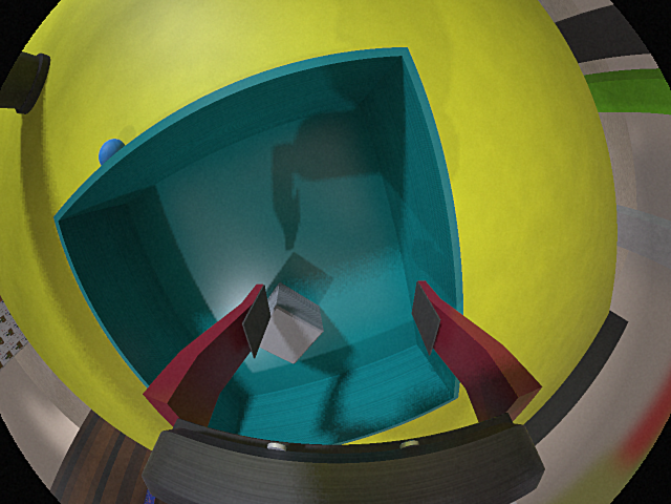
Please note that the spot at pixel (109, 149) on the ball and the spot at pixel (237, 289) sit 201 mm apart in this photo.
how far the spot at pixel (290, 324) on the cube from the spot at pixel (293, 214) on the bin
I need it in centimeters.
~9.8 centimeters
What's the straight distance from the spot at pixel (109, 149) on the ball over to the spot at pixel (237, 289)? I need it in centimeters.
20.1 centimeters
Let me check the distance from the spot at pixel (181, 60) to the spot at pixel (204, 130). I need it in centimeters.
~14.3 centimeters
